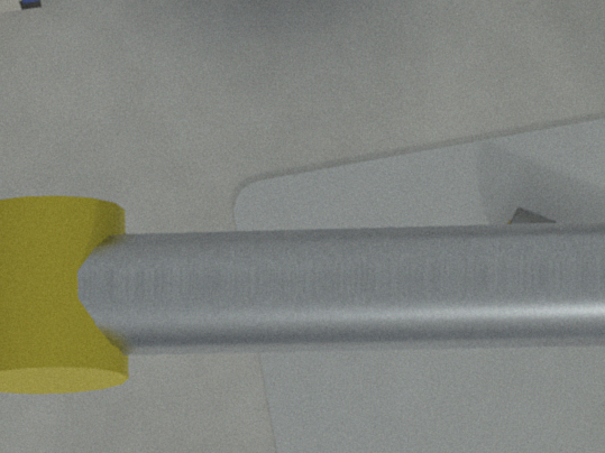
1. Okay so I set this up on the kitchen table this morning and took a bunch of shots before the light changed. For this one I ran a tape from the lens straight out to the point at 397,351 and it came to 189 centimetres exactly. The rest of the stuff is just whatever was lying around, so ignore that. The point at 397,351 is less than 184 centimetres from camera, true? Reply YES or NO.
NO
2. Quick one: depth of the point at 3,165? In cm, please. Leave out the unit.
191
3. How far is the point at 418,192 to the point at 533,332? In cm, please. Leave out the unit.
43
